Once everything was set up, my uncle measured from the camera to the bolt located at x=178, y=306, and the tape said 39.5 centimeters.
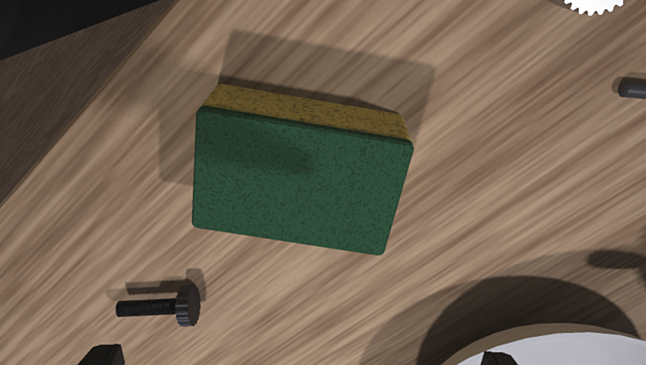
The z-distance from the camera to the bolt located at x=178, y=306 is 39.5 centimeters.
